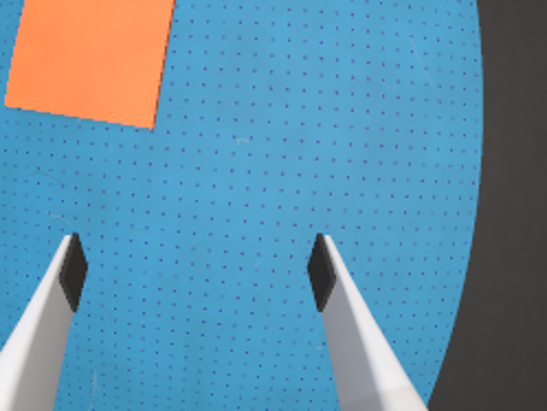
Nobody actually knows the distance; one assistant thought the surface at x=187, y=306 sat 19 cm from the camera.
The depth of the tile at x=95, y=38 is 19 cm.
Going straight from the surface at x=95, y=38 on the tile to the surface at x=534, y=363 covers 152 cm.
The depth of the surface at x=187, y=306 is 23 cm.
